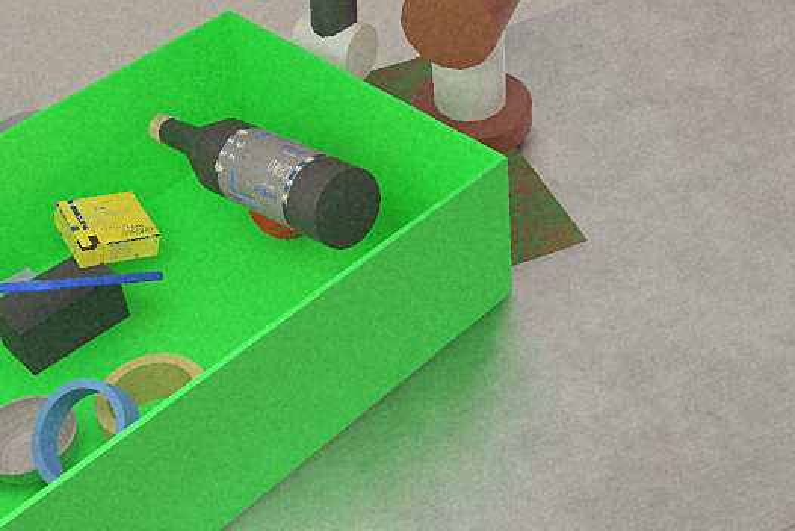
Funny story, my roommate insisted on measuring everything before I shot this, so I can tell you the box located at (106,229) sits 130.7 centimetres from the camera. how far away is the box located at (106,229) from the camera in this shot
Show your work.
Distance = 130.7 cm, as given
There's nothing to calculate: the depth is 130.7 cm.
